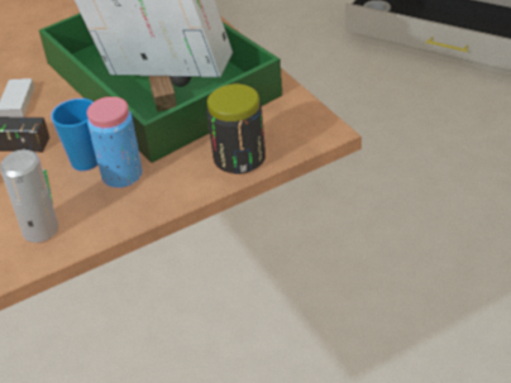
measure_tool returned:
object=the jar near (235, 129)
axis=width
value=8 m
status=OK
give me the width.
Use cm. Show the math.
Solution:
8 m can't be right, so I'll go by the picture.
Depth ≈ 119.0 cm
Edges: (210, 132), (262, 126)
Apparent size = √((262 - 210)² + (132 - 126)²) = 52 px
Focal length ≈ 820 px
Physical size = depth · apparent size / focal length = 119.0 · 52 / 820 = 7.5 cm
